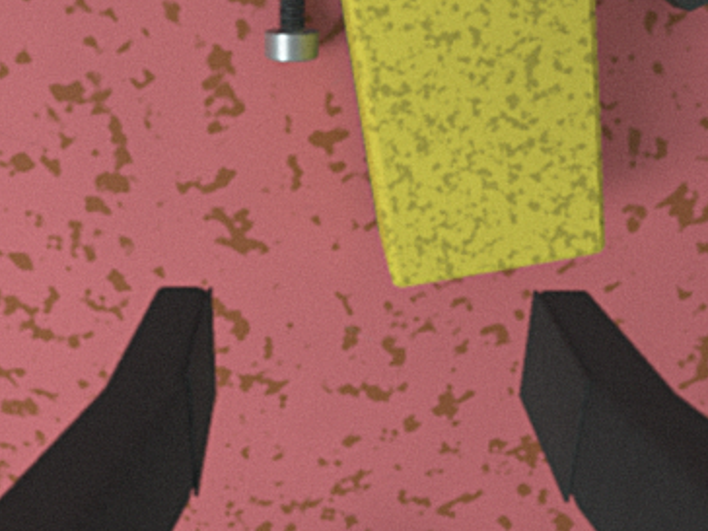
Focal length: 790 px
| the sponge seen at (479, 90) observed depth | 0.195m |
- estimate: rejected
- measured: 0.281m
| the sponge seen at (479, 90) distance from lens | 0.281m |
